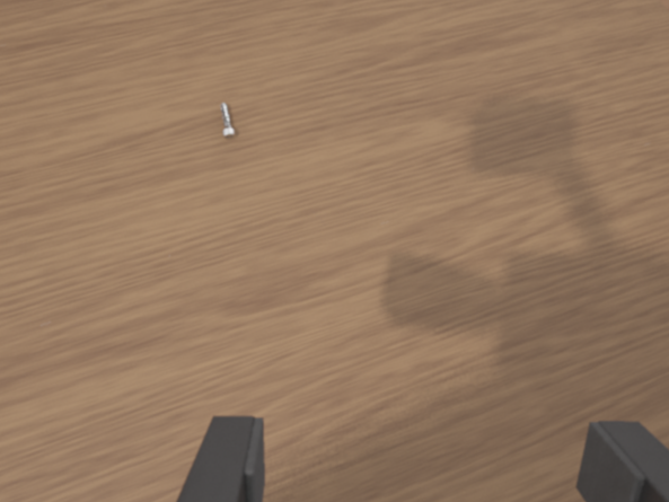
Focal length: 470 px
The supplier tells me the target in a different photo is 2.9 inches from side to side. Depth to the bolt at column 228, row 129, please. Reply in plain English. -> The depth is 11.5 inches.
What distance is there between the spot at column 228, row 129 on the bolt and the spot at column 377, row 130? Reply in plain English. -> Close to 3.8 inches.
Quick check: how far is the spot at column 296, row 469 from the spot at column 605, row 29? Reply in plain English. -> About 15 inches.
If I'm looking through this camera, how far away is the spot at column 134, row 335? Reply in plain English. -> Maybe 9.8 inches.
